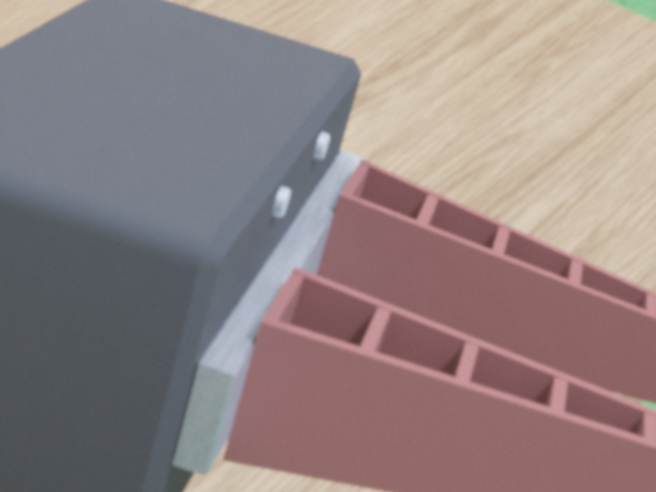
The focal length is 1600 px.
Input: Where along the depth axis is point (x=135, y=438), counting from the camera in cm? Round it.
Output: 23
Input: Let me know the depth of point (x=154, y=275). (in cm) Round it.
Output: 22
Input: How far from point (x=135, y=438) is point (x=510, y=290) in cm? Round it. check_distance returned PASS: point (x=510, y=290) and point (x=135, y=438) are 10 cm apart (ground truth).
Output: 10
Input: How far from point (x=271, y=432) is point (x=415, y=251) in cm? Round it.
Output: 7
